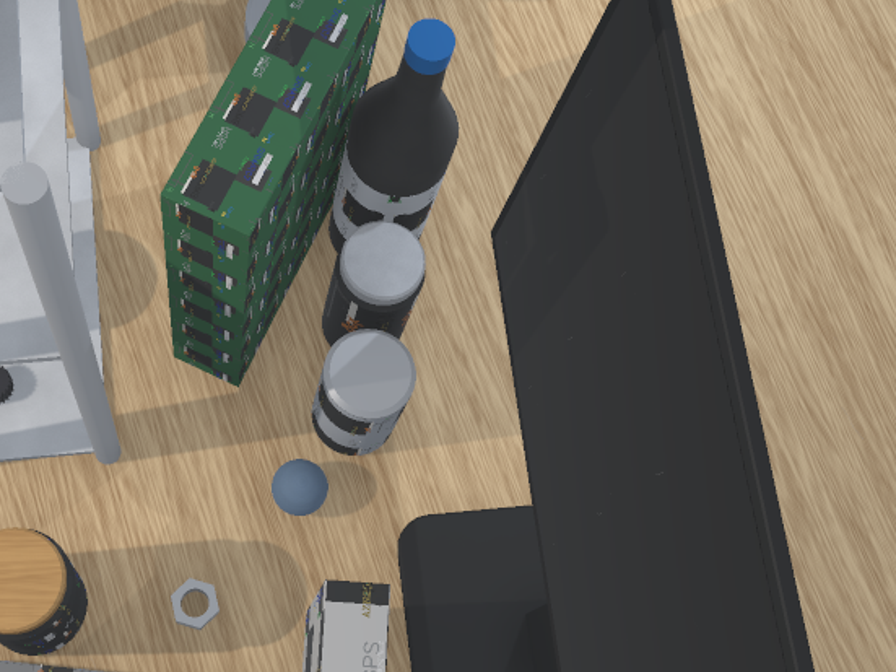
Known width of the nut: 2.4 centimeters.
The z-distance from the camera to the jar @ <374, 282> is 69.3 centimeters.
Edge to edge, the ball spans 3.1 centimeters.
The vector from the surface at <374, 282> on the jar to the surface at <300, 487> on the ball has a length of 12.6 centimeters.
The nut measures 2.4 centimeters across.
